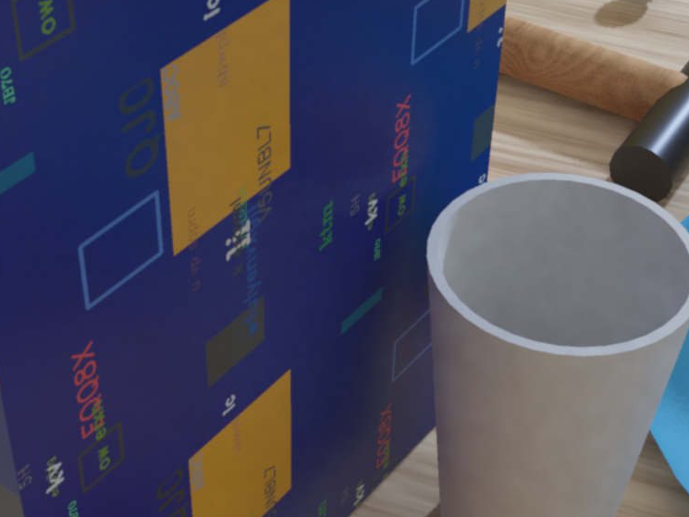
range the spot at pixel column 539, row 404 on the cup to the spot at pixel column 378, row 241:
6.2 cm
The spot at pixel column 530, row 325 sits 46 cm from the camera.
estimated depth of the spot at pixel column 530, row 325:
46 cm
